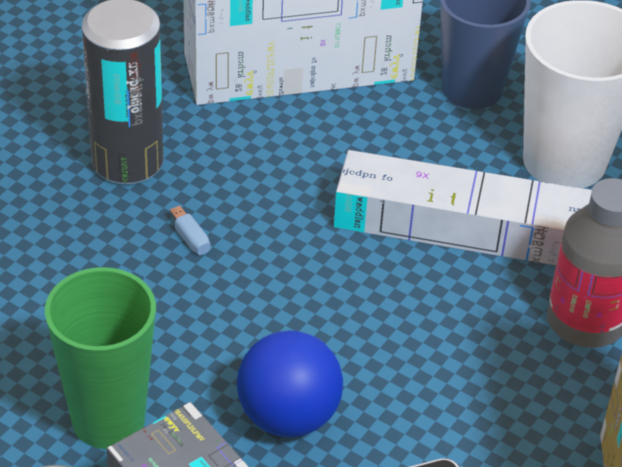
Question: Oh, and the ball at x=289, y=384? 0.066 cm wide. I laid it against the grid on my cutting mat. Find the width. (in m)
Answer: 0.066 cm can't be right. It looks like about 0.066 m.

